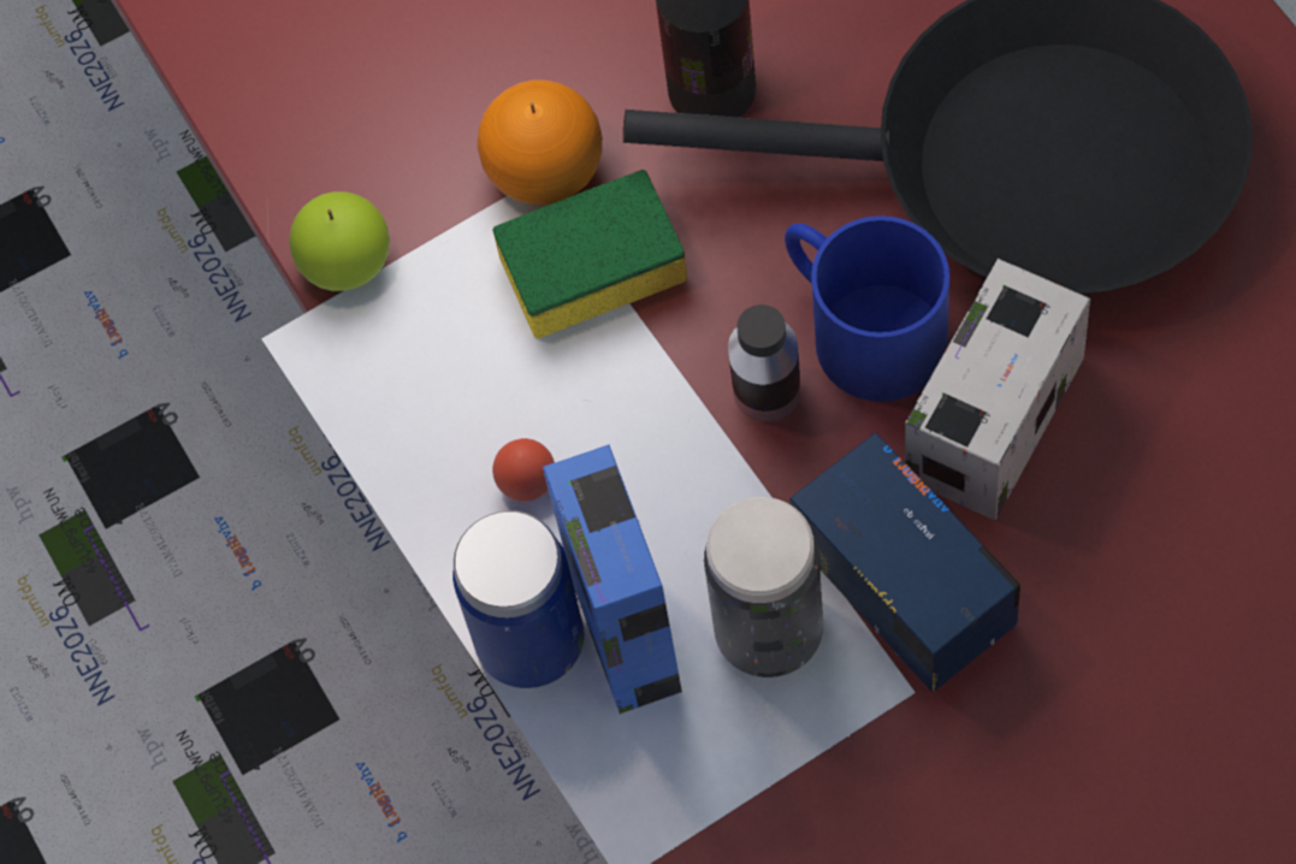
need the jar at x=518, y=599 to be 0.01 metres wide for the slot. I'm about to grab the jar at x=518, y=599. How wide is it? 0.07 metres, roughly.
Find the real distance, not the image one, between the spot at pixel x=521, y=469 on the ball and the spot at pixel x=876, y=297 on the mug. About 0.26 metres.
